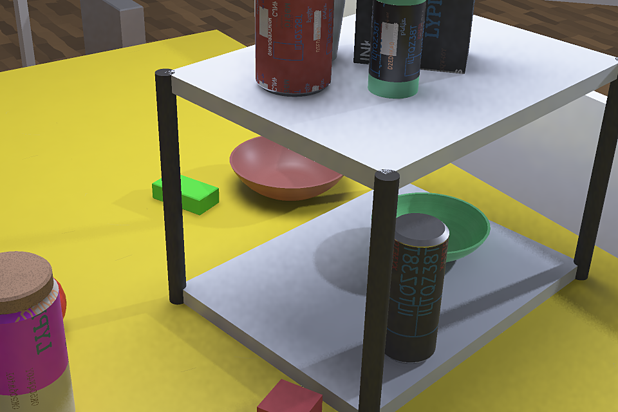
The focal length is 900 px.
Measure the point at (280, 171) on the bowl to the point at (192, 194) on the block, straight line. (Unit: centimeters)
approx. 14.3 centimetres
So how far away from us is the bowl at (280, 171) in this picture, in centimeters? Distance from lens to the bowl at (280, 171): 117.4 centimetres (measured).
117.4 centimetres
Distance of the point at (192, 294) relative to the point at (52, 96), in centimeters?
approx. 59.5 centimetres
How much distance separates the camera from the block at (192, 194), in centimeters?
approx. 107.9 centimetres
